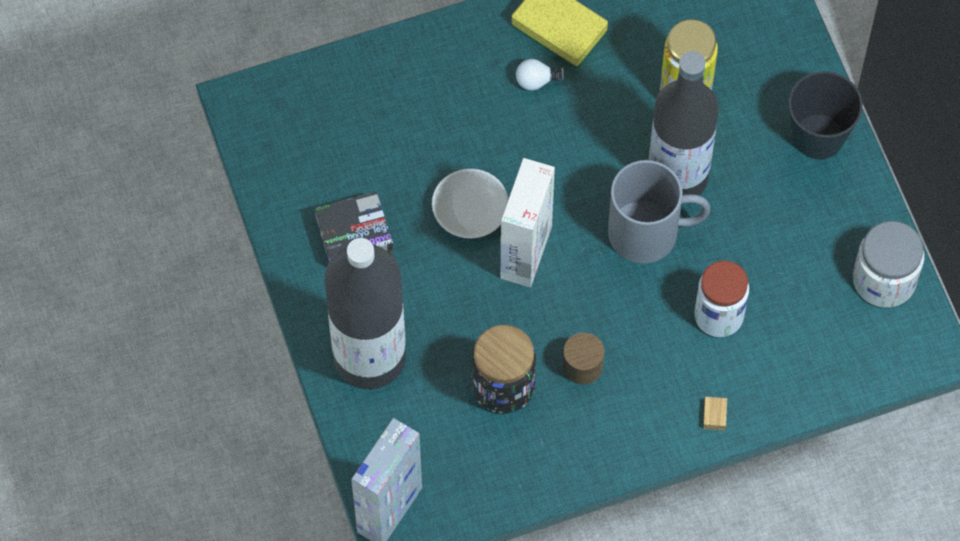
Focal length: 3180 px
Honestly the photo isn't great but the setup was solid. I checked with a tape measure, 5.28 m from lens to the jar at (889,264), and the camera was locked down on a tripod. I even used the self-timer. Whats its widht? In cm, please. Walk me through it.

Distance ≈ 528.0 cm (as stated)
Endpoints: (858, 255), (920, 273)
Size in the image = √((920 − 858)² + (273 − 255)²) = 65 px
Actual size = distance × size in the image / focal length = 528.0 × 65 / 3180 = 10.8 cm
